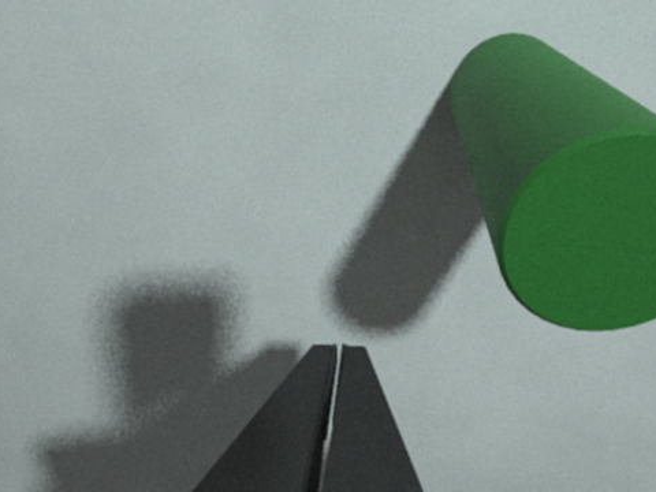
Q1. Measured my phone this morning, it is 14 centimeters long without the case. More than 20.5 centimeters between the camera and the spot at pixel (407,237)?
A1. No.

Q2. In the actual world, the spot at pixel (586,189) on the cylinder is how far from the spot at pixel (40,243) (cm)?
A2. 18.1 centimeters.

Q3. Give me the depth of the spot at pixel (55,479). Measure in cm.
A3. 25.4 centimeters.

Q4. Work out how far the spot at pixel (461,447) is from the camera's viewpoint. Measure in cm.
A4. 21.4 centimeters.

